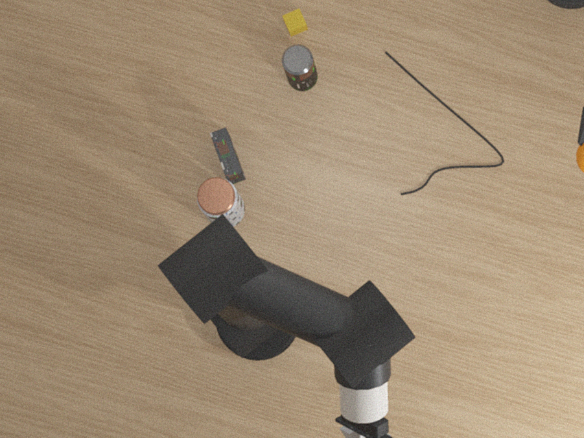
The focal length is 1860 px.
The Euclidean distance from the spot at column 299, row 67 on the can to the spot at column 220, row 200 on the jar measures 0.9 feet.
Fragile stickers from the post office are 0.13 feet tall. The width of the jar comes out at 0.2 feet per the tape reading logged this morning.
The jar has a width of 0.2 feet.
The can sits 9.6 feet from the camera.
